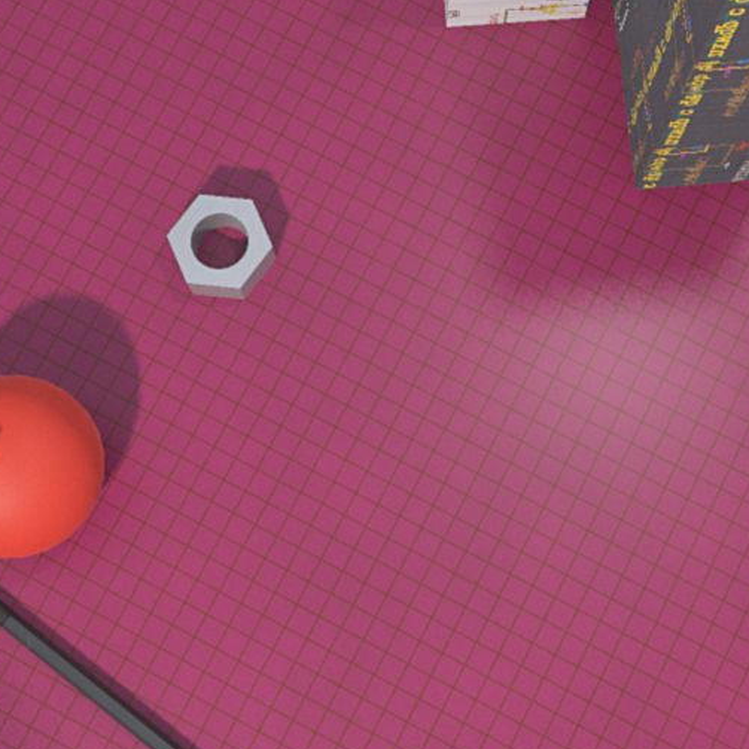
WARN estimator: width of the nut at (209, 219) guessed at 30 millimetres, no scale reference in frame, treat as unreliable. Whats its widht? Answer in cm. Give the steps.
Distance ~ 65.8 cm
Opposite edges: (181, 264), (264, 228)
Size in pixels = sqrt((264 - 181)**2 + (264 - 228)**2) = 90 px
Focal length ~ 1580 px
Physical size = distance * size in pixels / focal length = 65.8 * 90 / 1580 = 3.7 cm
